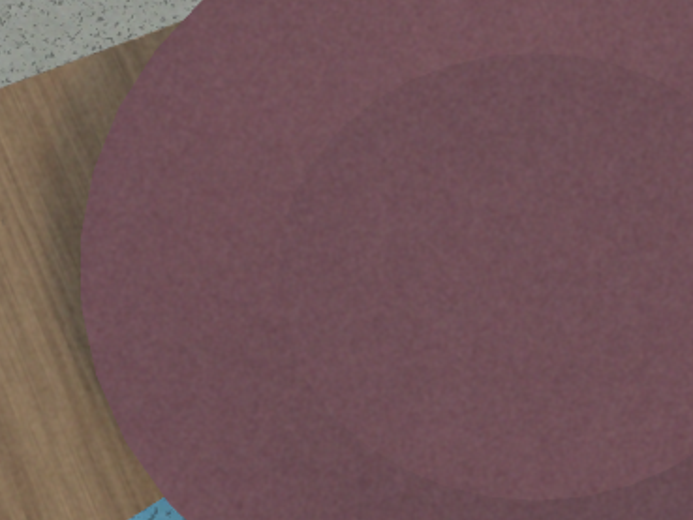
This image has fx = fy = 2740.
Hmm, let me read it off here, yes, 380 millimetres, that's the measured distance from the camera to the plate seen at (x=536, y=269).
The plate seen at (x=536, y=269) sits 380 millimetres from the camera.
